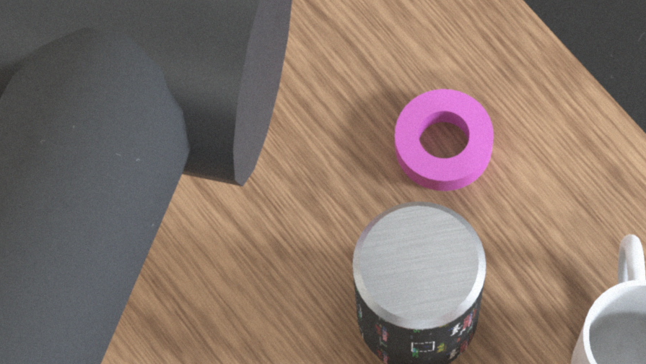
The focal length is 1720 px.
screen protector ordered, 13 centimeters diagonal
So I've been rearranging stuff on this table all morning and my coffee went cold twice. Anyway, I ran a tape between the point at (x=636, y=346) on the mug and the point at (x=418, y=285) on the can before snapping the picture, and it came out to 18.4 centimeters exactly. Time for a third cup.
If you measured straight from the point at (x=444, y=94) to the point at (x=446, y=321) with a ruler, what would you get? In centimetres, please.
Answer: 20.7
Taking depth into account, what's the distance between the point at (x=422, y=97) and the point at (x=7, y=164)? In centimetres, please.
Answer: 53.9
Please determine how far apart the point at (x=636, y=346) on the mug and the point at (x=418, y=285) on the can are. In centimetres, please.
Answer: 18.4
